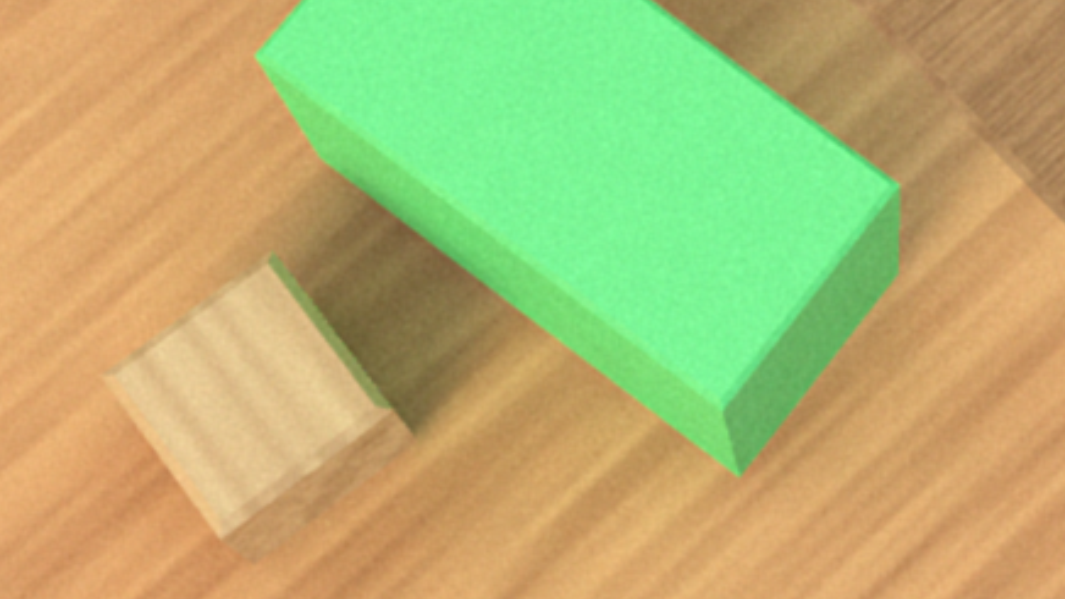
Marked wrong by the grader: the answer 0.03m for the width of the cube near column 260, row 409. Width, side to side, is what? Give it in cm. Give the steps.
Distance from the camera ~ 37.6 cm
Opposite edges: (171, 474), (343, 345)
Apparent span = sqrt((343 - 171)**2 + (474 - 345)**2) = 215 px
Focal length ~ 3400 px
Real span = distance from the camera * apparent span / focal length = 37.6 * 215 / 3400 = 2.4 cm
